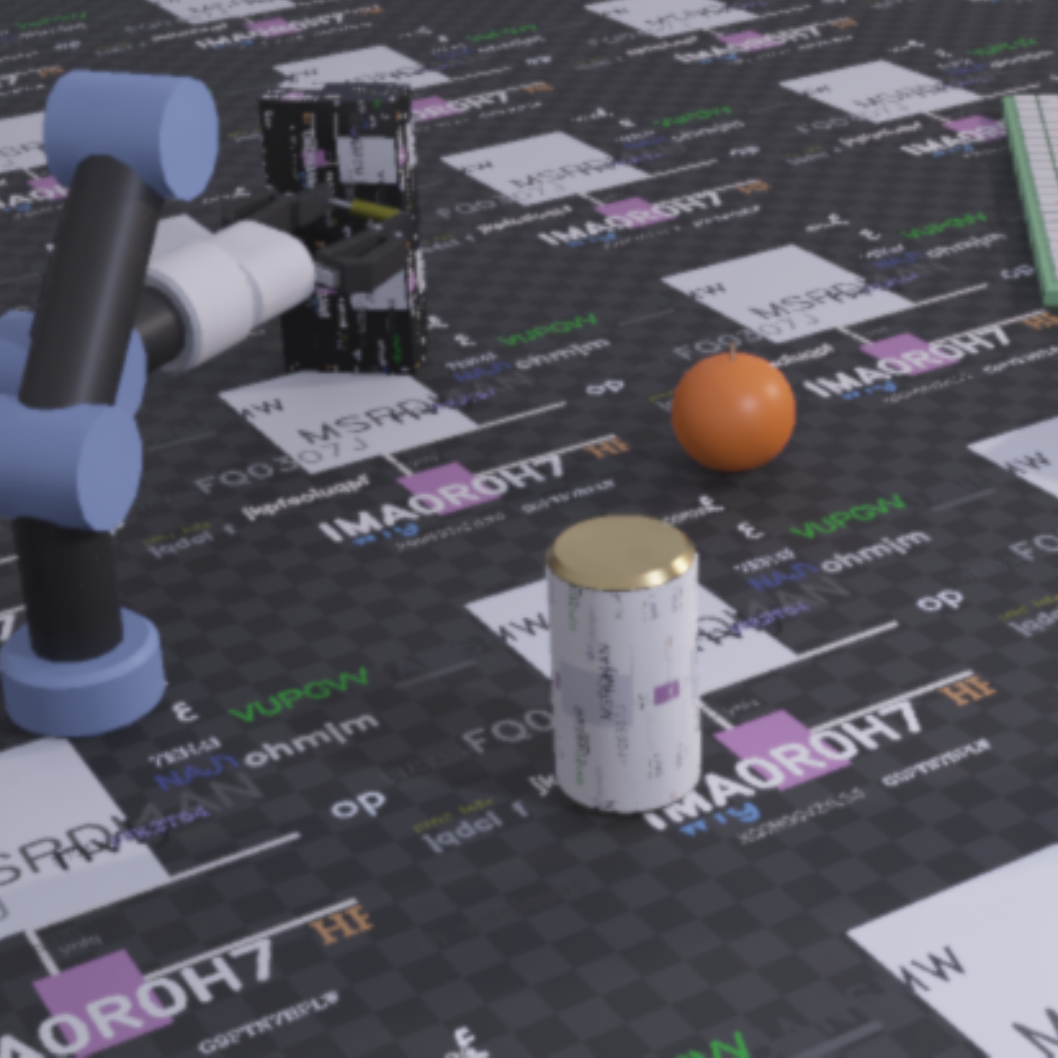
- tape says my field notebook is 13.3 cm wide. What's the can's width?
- 6.3 cm.
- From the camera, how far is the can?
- 101.8 cm.
